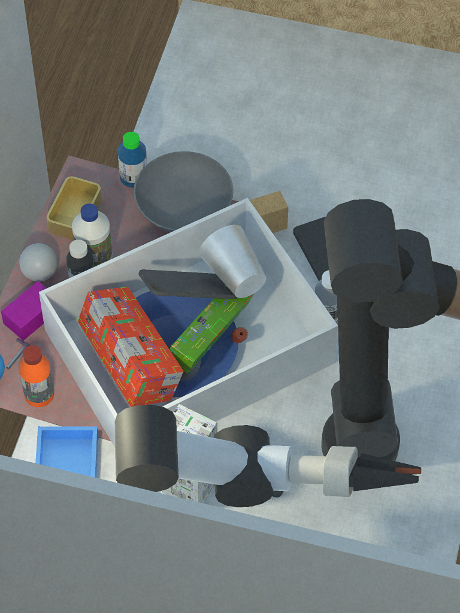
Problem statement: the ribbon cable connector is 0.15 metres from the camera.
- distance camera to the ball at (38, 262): 2.9 metres
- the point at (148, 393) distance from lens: 2.73 metres
